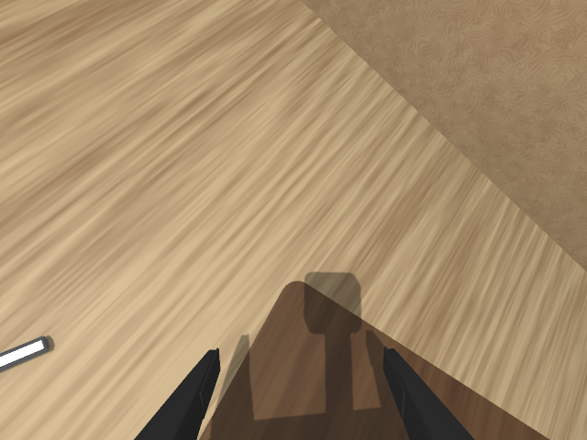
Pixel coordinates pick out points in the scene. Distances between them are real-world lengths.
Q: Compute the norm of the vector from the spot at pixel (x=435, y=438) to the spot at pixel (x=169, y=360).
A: Approximately 146 millimetres.
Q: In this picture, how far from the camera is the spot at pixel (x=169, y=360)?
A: Approximately 186 millimetres.
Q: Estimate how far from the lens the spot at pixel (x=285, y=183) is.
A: Approximately 237 millimetres.
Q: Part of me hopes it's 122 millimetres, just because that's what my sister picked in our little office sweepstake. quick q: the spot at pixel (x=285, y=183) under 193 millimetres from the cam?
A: No.
